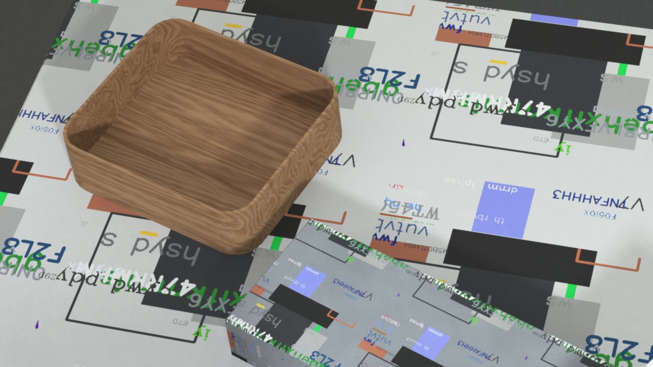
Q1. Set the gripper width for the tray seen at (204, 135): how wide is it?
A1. 13.8 cm

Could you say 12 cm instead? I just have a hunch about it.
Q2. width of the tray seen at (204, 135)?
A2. 13.8 cm

